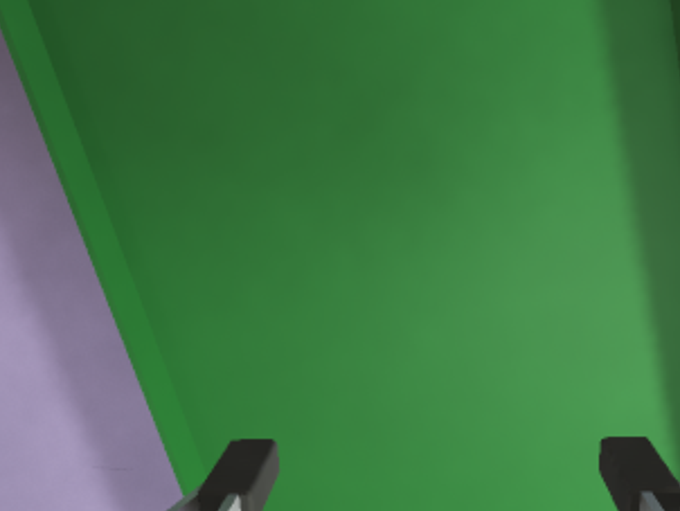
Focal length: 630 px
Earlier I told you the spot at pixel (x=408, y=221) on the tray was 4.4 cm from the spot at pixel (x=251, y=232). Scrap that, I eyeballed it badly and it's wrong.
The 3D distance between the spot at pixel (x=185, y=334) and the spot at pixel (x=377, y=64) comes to 12.1 cm.
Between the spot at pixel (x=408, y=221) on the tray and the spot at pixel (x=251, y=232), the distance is 5.7 cm.
